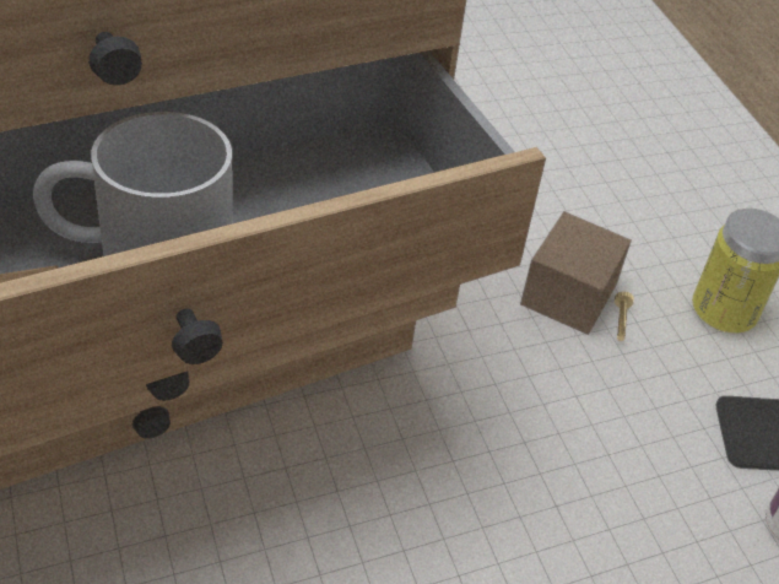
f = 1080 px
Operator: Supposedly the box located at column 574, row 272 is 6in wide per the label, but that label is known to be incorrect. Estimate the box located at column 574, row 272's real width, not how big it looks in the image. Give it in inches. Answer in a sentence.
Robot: Edge to edge, the box located at column 574, row 272 spans 3.2in.
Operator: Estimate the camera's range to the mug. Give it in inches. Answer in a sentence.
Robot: The mug has a depth from the camera of 27.3in.
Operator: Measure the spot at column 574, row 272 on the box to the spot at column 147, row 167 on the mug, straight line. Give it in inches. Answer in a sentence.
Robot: The Euclidean distance from the spot at column 574, row 272 on the box to the spot at column 147, row 167 on the mug measures 16.9in.
